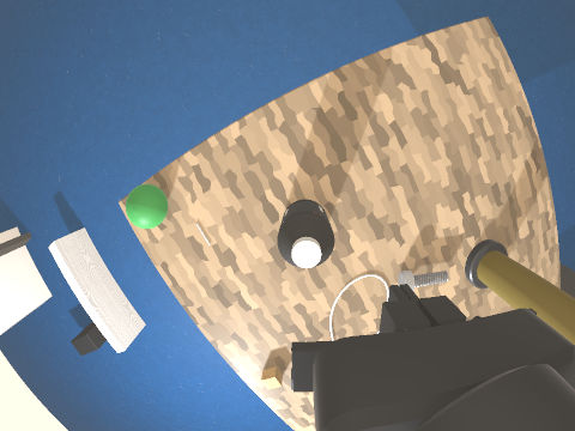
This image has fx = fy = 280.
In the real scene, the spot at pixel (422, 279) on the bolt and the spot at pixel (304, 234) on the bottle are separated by 9.1 inches, point to point.
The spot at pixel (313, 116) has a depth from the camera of 14.7 inches.
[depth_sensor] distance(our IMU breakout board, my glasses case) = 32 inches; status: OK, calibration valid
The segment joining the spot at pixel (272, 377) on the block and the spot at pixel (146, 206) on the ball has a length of 14.2 inches.
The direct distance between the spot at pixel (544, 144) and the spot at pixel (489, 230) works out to 61.9 inches.
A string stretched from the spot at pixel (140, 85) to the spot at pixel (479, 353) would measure 65.1 inches.
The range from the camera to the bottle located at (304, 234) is 11.5 inches.
